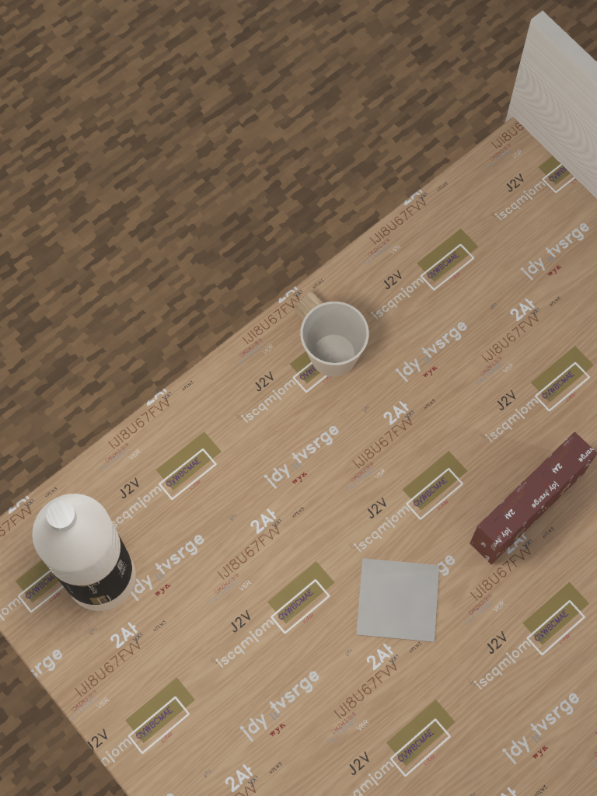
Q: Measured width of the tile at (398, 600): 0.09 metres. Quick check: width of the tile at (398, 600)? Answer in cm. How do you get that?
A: Physical size ≈ 9.0 cm (from the question)
So the width is 9.0 cm.
